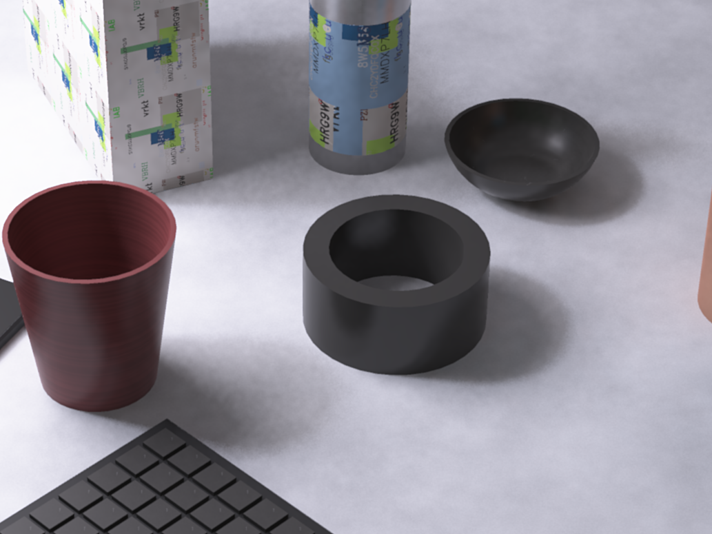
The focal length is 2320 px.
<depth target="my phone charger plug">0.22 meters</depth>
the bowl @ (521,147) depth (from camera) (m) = 1.45
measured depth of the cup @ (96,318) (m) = 1.2
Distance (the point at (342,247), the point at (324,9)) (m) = 0.15
